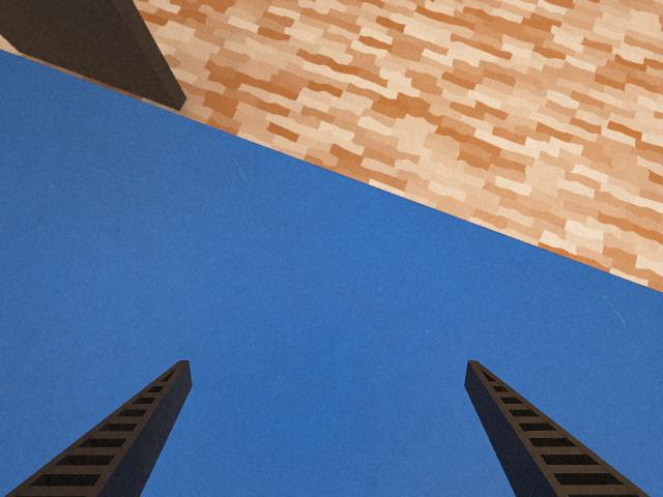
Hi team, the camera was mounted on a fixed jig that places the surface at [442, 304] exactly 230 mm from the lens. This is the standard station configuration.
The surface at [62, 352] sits 216 mm from the camera.
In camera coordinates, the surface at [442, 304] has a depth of 230 mm.
